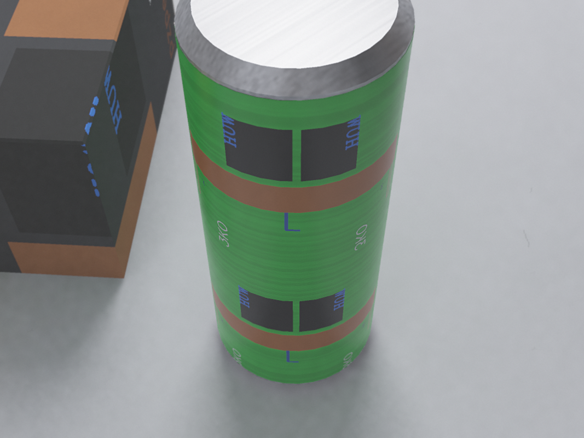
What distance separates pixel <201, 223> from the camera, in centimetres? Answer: 30.7 centimeters
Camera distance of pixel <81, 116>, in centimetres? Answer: 24.2 centimeters
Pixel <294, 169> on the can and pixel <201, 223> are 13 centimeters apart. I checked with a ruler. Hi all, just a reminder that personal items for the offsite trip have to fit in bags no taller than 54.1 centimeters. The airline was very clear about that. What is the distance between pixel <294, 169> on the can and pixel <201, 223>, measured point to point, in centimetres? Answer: 13 centimeters
